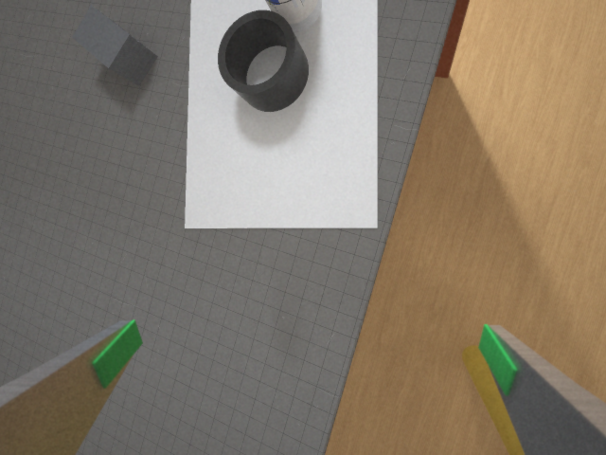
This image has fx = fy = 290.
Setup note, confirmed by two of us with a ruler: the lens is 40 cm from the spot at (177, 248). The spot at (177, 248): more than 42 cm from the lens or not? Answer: No
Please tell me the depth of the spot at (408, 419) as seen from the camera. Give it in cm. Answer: 106
